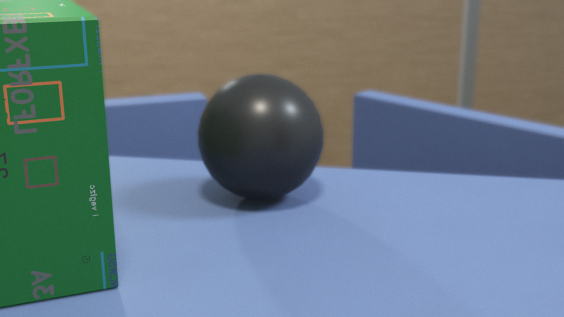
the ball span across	4.1 cm
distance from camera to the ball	22.9 cm
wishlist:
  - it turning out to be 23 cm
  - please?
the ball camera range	22.9 cm
